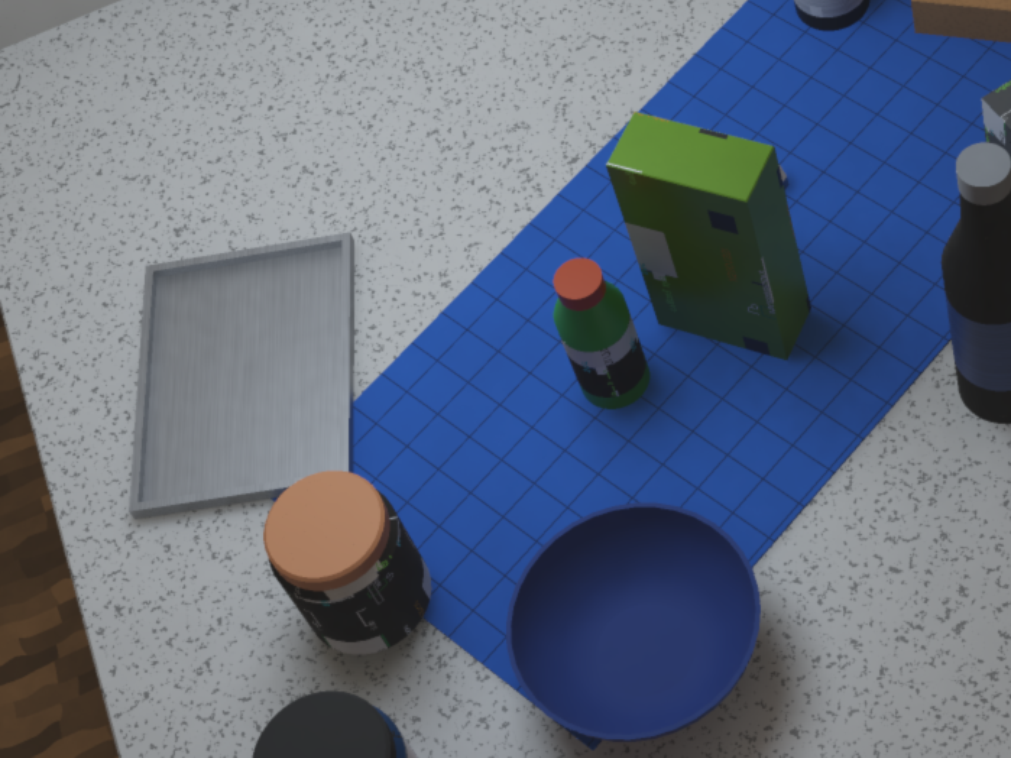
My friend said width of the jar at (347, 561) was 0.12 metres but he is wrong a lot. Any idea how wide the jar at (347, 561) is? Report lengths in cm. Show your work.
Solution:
Distance ≈ 134.6 cm
Endpoints: (290, 600), (402, 525)
Span in the image = √((402 − 290)² + (600 − 525)²) = 135 px
Focal length ≈ 2290 px
Actual span = distance × span in the image / focal length = 134.6 × 135 / 2290 = 7.9 cm
